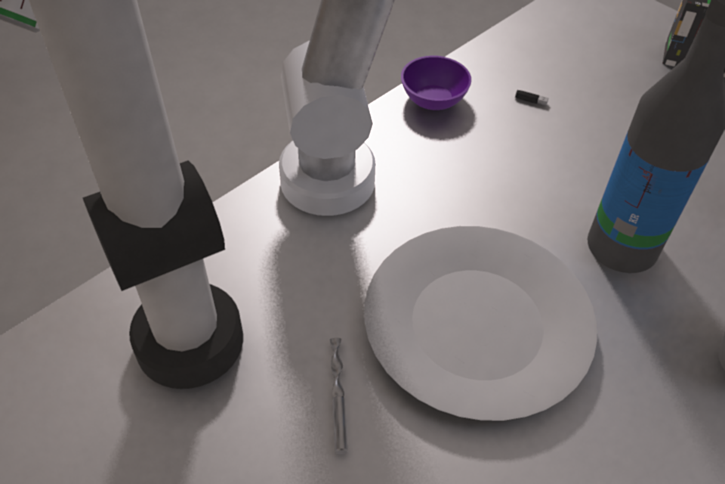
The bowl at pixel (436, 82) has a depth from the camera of 971 millimeters.
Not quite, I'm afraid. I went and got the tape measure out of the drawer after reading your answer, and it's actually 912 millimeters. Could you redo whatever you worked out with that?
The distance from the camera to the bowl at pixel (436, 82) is 912 millimeters.
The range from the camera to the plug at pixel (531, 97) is 893 millimeters.
